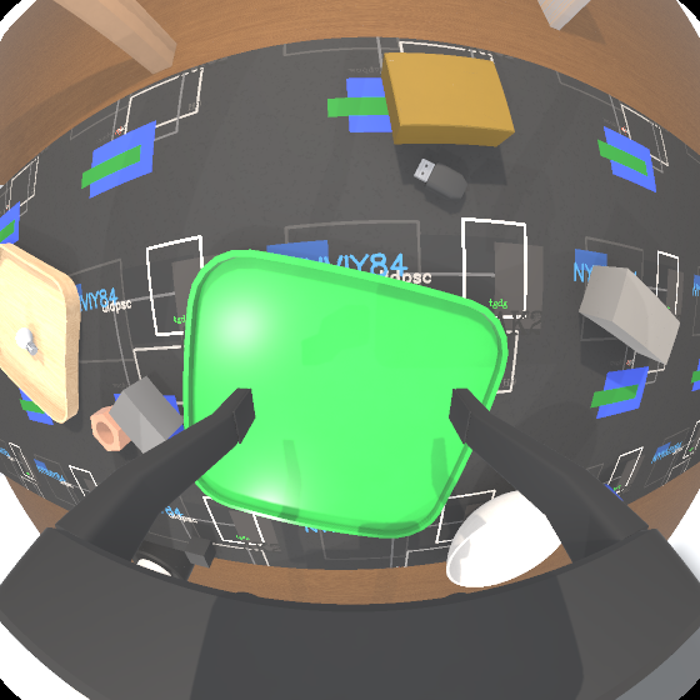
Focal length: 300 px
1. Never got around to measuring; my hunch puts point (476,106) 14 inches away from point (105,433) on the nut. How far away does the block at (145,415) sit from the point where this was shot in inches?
Around 7.3 inches.
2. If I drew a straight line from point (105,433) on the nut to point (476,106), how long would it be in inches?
Around 15.9 inches.
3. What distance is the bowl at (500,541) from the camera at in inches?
Around 9.9 inches.
